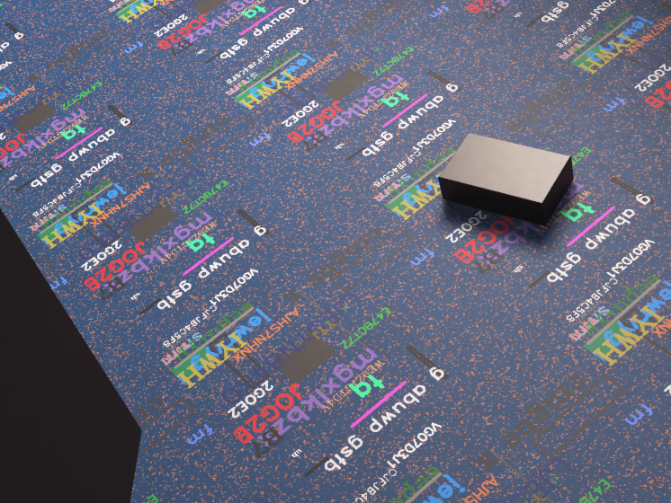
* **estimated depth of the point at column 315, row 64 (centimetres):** 117.2
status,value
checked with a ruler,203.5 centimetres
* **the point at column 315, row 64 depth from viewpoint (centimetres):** 203.5
